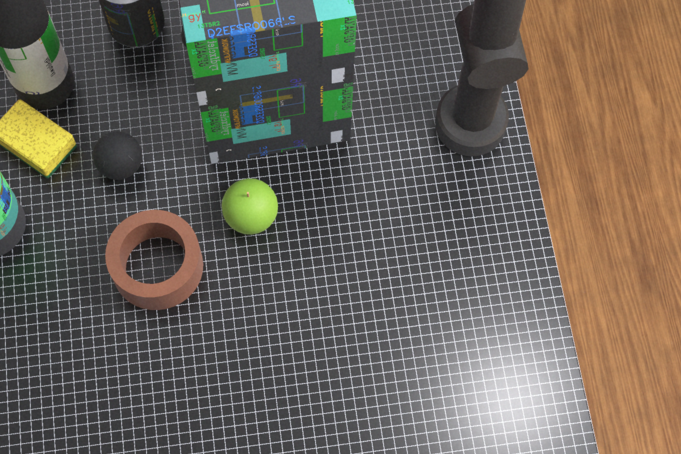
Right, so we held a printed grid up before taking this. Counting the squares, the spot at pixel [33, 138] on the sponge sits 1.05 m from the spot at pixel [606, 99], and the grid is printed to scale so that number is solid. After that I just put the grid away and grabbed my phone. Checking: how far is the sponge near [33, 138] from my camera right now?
1.07 m
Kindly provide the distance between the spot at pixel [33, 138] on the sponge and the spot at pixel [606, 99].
1.05 m
